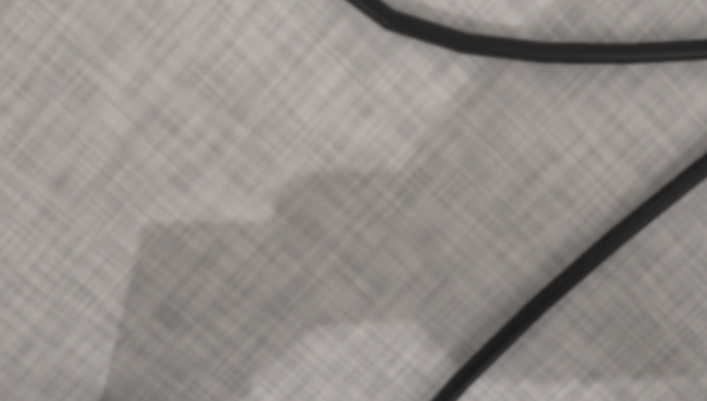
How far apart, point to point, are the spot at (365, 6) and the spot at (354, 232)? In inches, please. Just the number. 1.5
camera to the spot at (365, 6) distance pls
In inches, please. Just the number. 5.3
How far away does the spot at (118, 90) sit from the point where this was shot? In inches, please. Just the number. 5.5
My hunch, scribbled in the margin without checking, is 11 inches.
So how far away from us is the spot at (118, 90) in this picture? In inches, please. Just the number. 5.5
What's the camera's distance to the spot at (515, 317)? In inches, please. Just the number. 5.8
